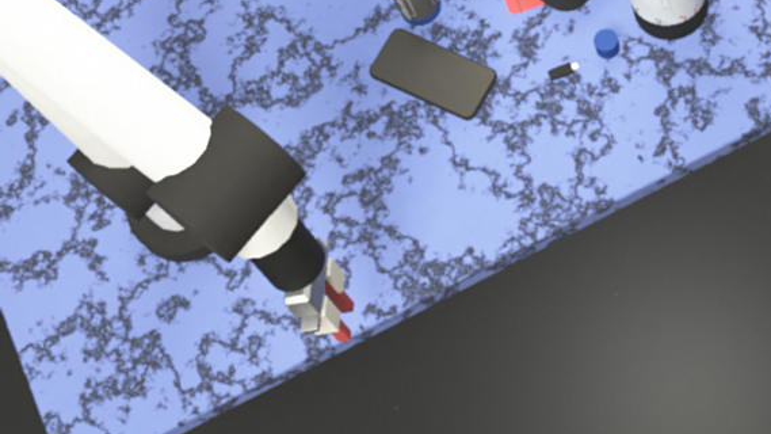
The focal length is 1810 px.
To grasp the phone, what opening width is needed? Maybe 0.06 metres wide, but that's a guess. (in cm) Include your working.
Depth ≈ 210.5 cm
Edges: (421, 99), (444, 48)
Size in the image = √((444 − 421)² + (99 − 48)²) = 56 px
True size = depth × size in the image ÷ focal length = 210.5 × 56 ÷ 1810 = 6.5 cm
